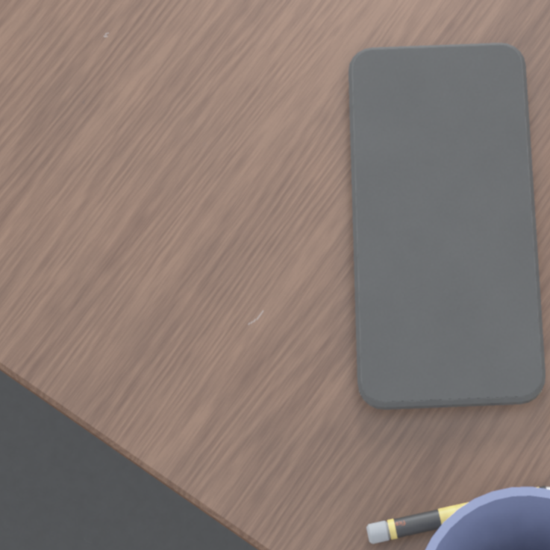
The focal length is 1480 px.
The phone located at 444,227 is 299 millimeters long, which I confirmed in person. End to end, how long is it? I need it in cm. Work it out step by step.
Physical size ~ 29.9 cm (your figure)
So the length is 29.9 cm.
